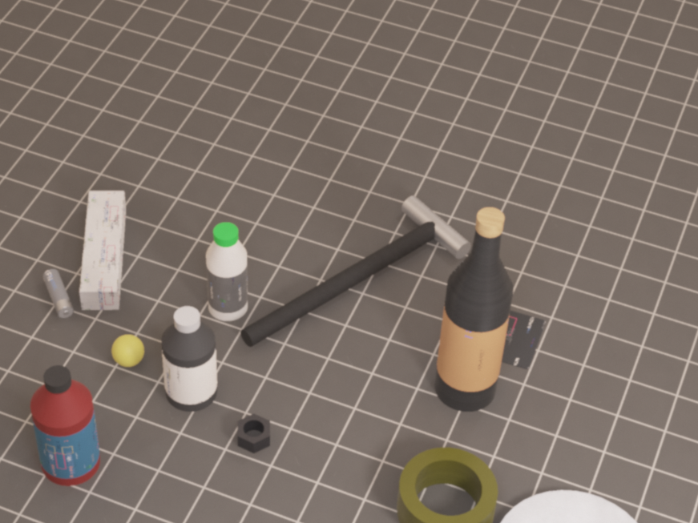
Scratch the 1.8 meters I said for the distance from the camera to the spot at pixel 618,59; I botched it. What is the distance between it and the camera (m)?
2.38
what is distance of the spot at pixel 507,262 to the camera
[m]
2.09
